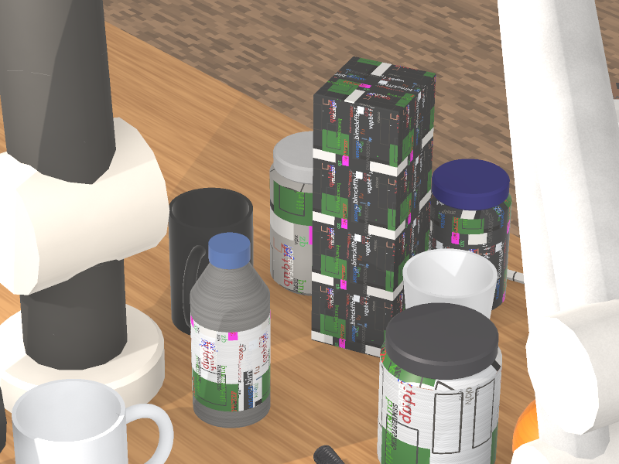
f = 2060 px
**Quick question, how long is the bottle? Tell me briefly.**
The overall length of the bottle works out to 15 cm.

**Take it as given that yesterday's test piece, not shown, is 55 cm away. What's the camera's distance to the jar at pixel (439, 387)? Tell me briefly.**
The depth of the jar at pixel (439, 387) is 142 cm.

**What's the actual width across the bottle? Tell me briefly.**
The bottle measures 6 cm across.

